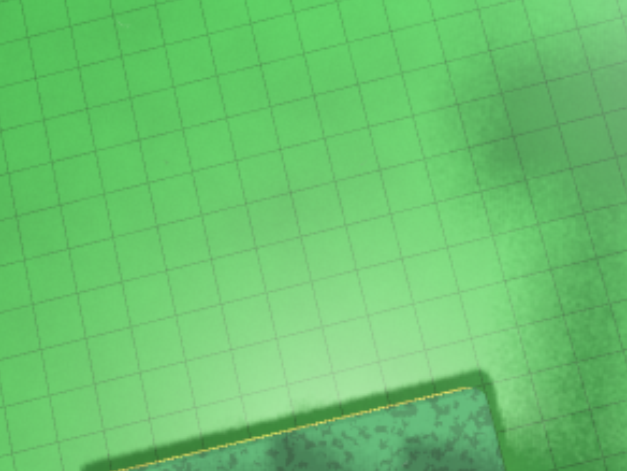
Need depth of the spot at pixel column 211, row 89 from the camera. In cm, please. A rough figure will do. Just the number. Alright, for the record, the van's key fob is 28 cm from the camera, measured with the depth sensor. 24
